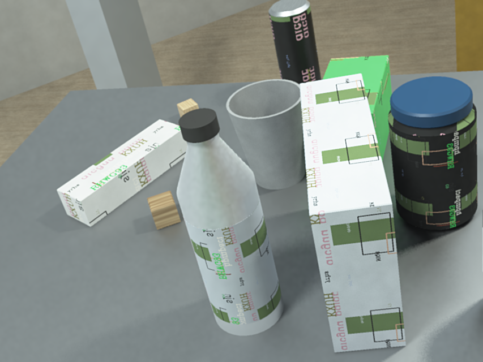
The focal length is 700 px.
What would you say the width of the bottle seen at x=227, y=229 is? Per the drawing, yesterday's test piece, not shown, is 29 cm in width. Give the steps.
Distance ≈ 57.4 cm
Endpoints: (188, 231), (262, 212)
Size in pixels = √((262 - 188)² + (231 - 212)²) = 76 px
Real size = distance · size in pixels / focal length = 57.4 · 76 / 700 = 6.2 cm
